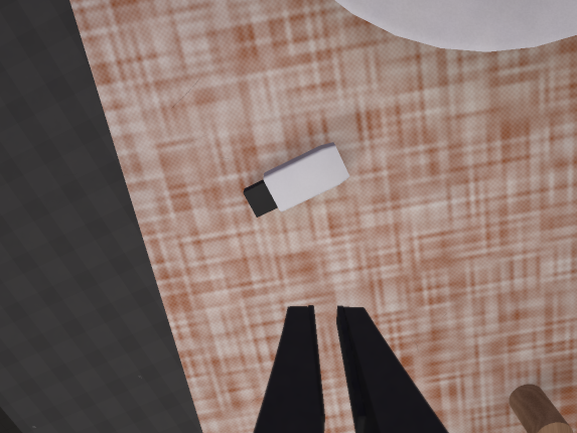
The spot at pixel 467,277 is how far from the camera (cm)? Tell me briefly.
The camera sees the spot at pixel 467,277 at a depth of 24 cm.
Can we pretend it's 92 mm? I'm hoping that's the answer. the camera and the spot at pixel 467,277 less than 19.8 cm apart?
No.
